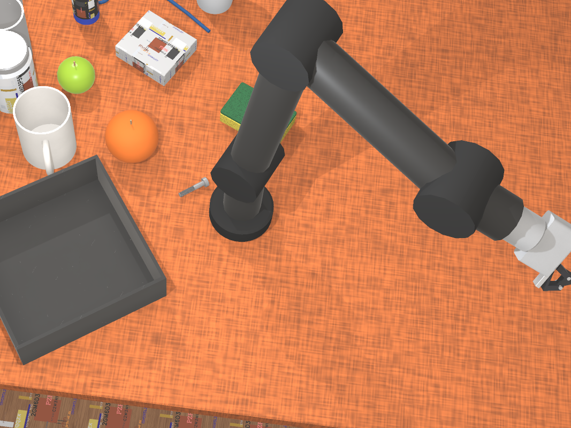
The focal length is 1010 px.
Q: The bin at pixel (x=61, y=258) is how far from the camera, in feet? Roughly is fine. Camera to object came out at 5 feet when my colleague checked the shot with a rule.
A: 5 feet
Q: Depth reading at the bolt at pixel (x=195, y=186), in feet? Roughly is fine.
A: 5 feet
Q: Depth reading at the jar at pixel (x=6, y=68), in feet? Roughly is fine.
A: 5 feet
